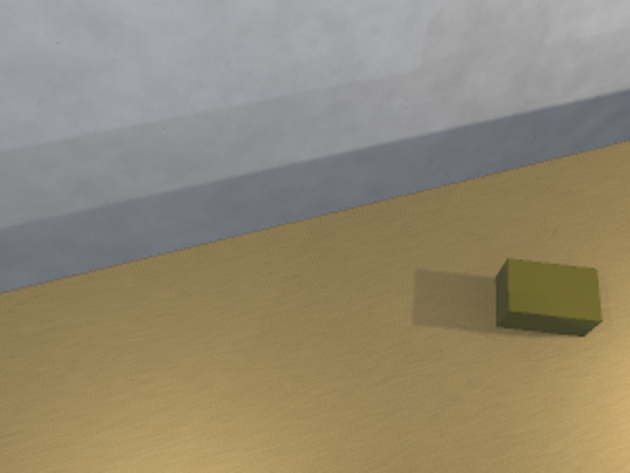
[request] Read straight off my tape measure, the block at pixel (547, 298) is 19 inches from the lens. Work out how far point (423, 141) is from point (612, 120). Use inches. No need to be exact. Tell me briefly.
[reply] Straight line: 17 inches.
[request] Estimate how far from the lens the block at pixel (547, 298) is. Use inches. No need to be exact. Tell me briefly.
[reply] It's 19 inches, as stated.
